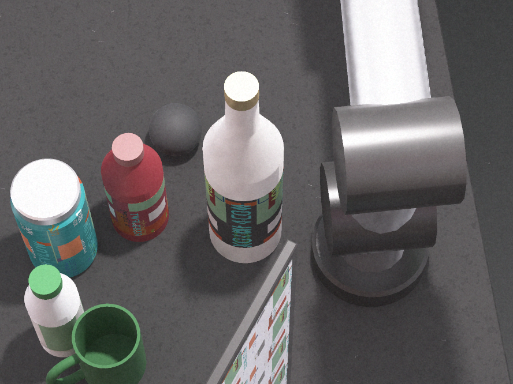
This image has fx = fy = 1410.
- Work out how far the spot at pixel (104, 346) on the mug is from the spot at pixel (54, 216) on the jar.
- 0.17 m.
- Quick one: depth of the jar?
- 1.33 m.
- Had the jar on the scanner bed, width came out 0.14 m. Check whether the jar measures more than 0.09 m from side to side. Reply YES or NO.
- YES.
